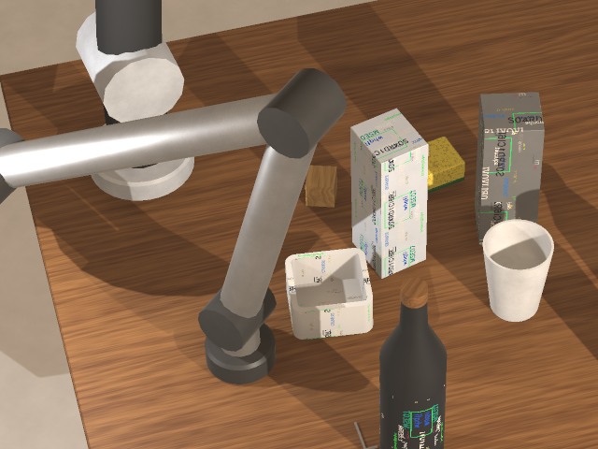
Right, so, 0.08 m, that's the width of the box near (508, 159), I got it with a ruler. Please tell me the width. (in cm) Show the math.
Actual span ~ 8.0 cm (your figure)
No estimate is needed, so the answer is 8.0 cm.
